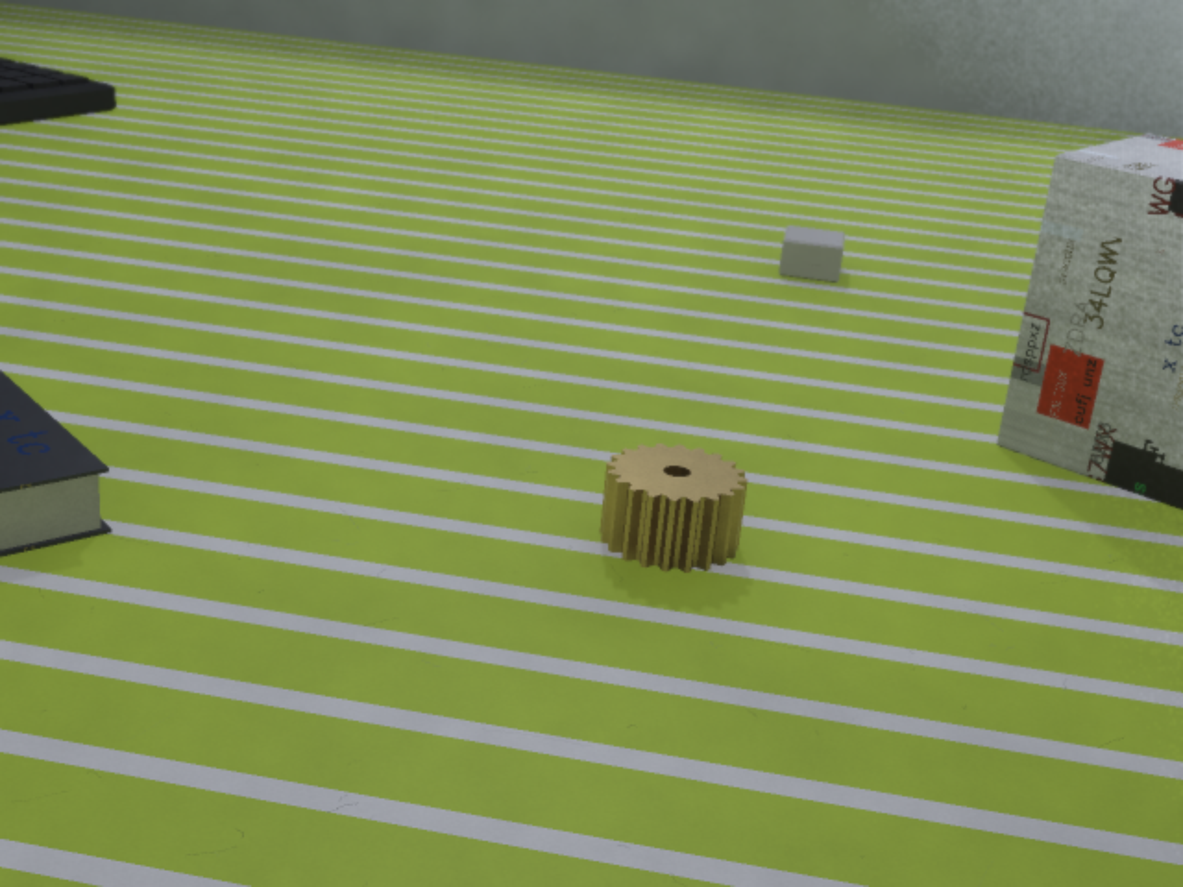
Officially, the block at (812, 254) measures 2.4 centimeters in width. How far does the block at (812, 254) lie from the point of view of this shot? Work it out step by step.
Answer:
Physical size ~ 2.4 cm (given)
Edges: (781, 249), (842, 257)
Size in pixels = sqrt((842 - 781)**2 + (257 - 249)**2) = 62 px
Focal length ~ 1510 px
Distance from the camera = focal length * physical size / size in pixels = 1510 * 2.4 / 62 = 58.5 cm
